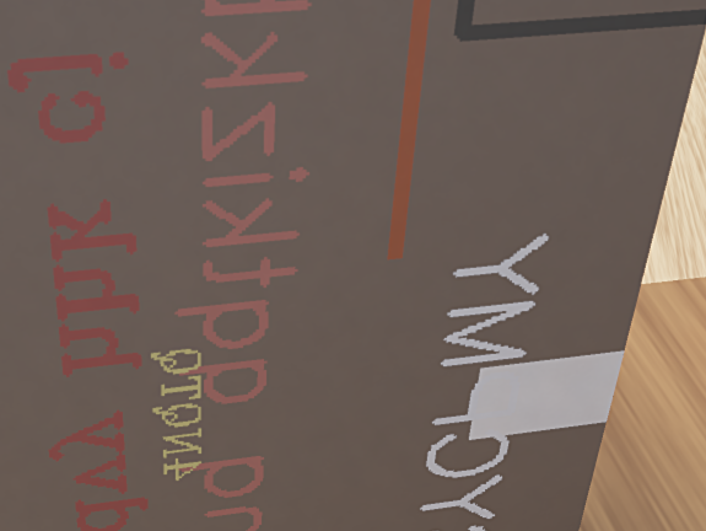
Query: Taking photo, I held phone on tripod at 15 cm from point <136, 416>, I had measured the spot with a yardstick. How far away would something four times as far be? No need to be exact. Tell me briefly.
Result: Going by the figure you gave, it's 60 cm.
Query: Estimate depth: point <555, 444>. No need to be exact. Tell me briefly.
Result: The z-distance from the camera to point <555, 444> is 17 cm.
